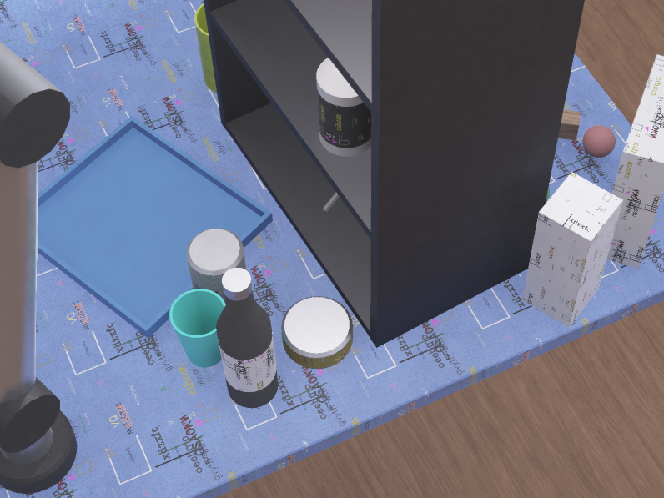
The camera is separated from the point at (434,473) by 219 centimetres.
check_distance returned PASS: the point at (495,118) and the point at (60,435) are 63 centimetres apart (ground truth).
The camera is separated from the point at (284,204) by 174 centimetres.
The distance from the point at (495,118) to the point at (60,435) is 63 centimetres.
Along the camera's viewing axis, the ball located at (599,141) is 175 centimetres out.
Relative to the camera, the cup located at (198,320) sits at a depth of 161 centimetres.
